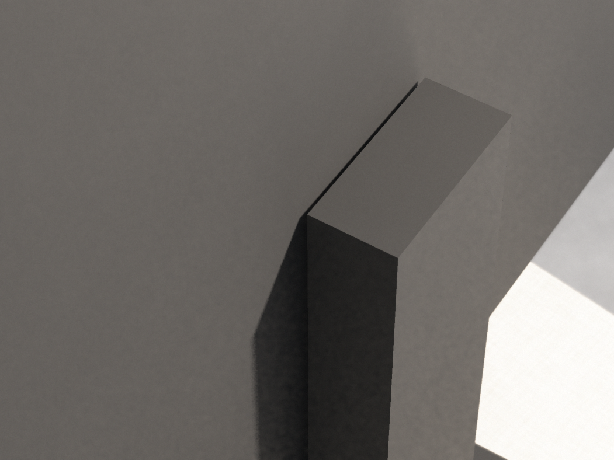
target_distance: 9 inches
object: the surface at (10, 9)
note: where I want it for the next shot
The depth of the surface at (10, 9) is 12 inches.
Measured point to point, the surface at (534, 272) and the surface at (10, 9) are 20 inches apart.
